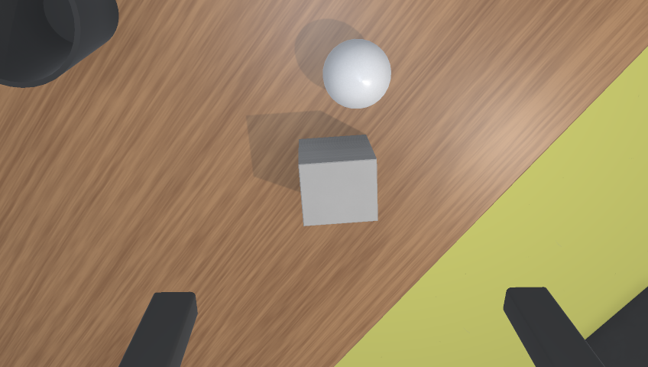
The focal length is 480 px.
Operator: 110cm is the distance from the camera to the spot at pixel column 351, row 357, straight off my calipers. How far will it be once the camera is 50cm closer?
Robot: 60cm
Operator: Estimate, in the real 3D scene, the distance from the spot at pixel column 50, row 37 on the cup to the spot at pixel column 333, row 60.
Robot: About 14.6cm
